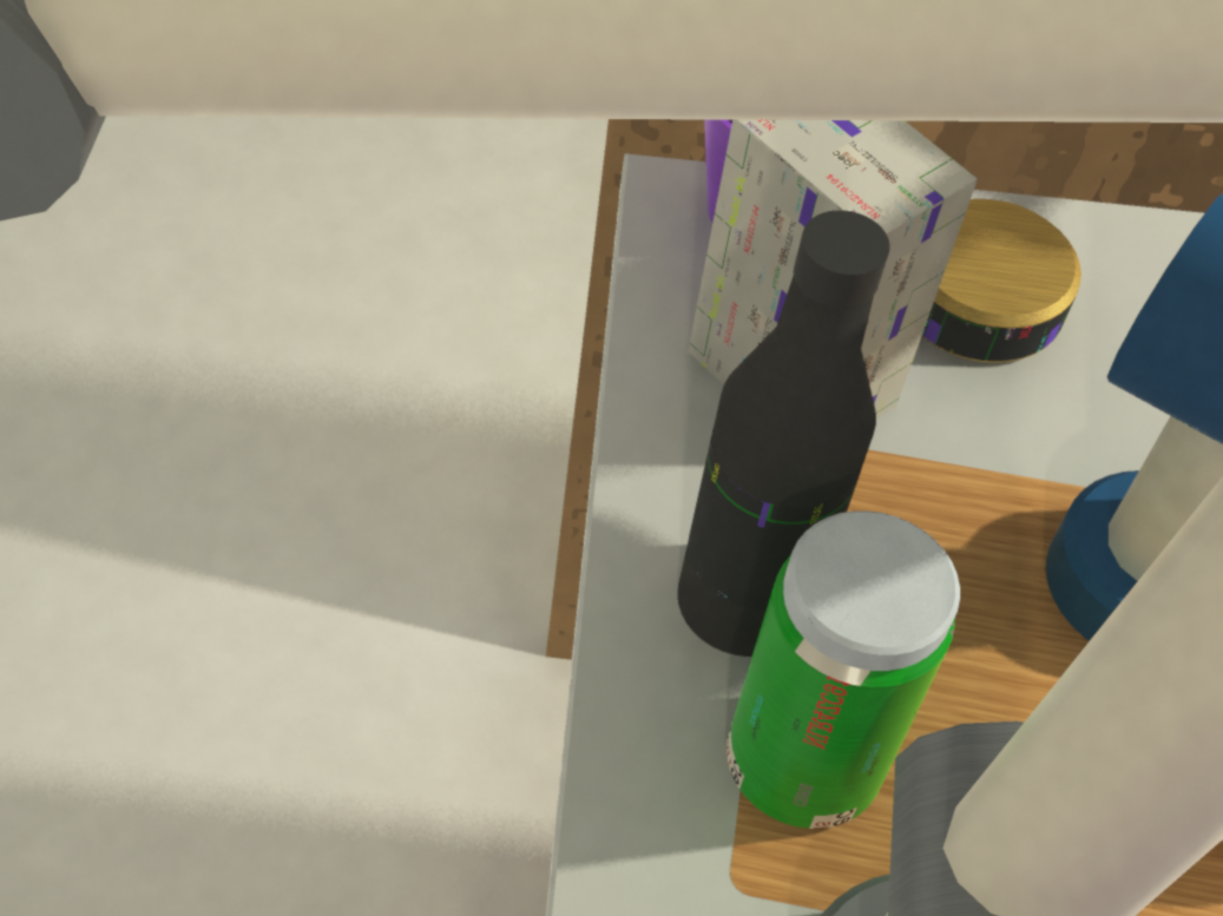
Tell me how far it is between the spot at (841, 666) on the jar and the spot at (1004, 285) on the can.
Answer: 12.2 inches.
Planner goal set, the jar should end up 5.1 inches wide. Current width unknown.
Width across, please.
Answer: 2.5 inches.
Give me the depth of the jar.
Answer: 24.7 inches.
